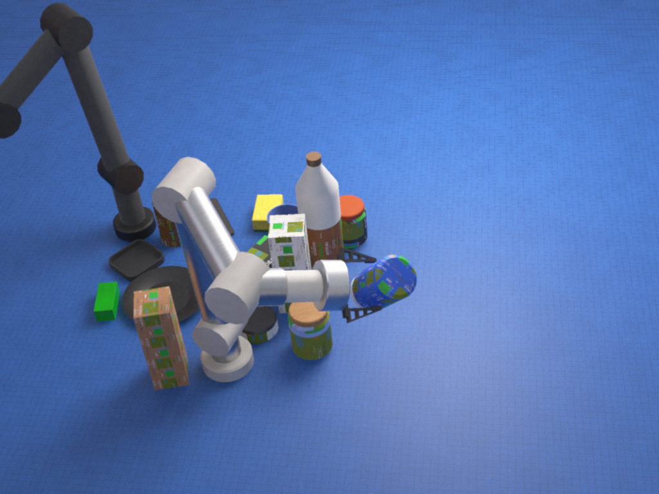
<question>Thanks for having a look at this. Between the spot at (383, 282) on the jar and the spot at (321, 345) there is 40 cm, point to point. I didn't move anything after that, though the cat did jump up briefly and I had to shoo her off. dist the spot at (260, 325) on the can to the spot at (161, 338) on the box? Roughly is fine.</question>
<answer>Straight line: 24 cm.</answer>
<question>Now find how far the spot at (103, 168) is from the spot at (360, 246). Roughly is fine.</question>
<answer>I get 60 cm.</answer>
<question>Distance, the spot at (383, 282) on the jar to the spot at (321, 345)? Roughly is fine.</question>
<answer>40 cm, going by the figure you gave.</answer>
